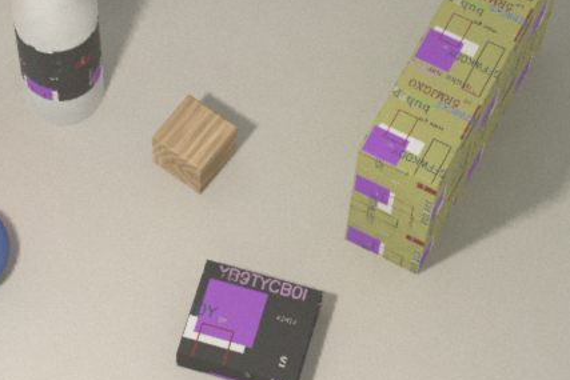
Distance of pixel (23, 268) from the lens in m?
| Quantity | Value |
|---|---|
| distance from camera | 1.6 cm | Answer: That 1.6 cm doesn't fit this picture. I'd estimate 1.57m.
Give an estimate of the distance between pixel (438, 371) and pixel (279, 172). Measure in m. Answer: 0.19m
